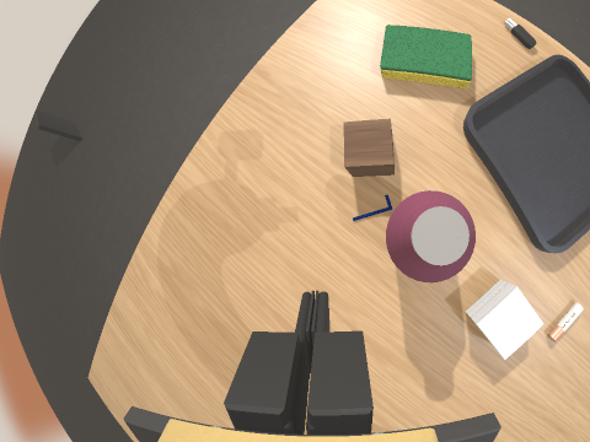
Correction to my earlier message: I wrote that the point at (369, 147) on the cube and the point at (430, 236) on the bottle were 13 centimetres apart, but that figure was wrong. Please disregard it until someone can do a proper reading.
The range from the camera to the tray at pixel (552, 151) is 22 centimetres.
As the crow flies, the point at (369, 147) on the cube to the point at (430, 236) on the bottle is 15 centimetres.
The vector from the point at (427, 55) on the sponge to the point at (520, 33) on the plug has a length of 14 centimetres.
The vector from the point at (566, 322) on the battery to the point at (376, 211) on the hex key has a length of 25 centimetres.
